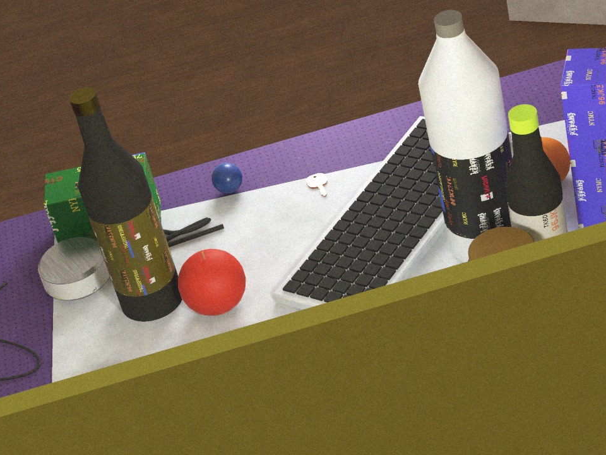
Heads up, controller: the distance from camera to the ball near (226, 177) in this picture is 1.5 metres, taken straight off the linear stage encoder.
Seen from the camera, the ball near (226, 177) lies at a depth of 1.5 metres.
